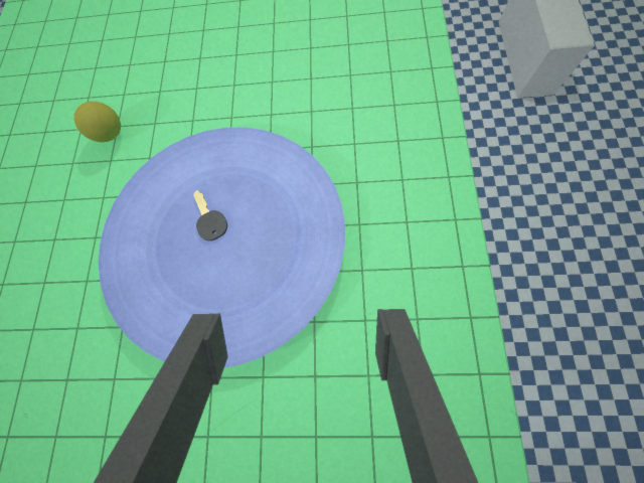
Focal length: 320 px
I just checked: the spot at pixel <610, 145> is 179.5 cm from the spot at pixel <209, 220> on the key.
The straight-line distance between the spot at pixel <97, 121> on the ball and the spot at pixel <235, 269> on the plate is 25.2 cm.
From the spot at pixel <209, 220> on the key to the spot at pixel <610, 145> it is 179.5 cm.
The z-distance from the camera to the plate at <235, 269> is 35.4 cm.
